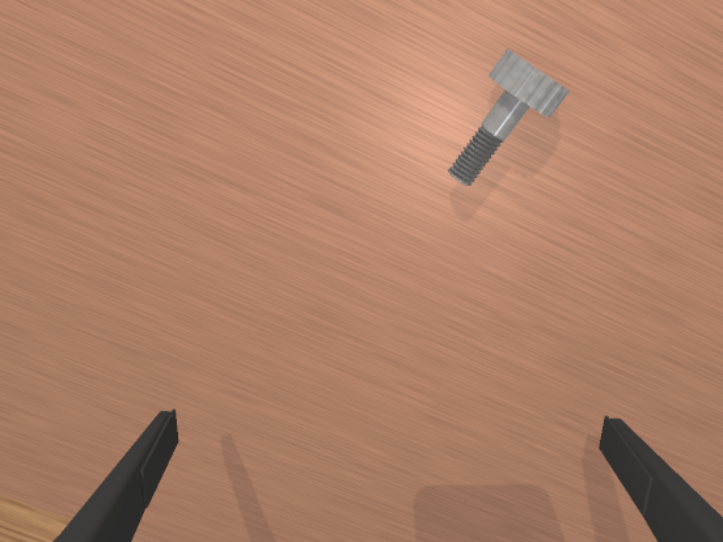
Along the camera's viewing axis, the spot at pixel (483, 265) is 5.3 inches out.
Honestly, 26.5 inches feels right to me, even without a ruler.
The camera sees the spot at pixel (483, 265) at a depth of 5.3 inches.
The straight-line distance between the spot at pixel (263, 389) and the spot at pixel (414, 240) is 2.4 inches.
